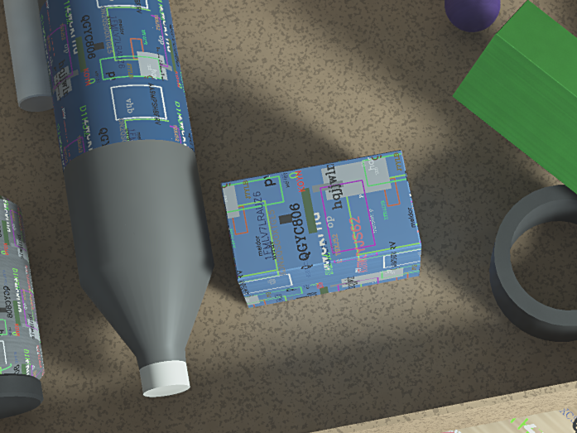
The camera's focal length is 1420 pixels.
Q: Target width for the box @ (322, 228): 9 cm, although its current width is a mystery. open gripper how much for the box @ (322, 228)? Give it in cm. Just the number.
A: 12
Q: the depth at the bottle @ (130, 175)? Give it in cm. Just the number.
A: 91
